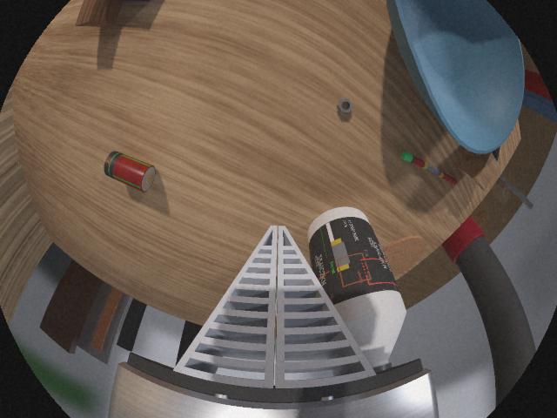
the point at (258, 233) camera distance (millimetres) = 193
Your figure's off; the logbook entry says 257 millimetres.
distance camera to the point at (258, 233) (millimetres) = 257
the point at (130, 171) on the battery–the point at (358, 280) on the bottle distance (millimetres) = 265
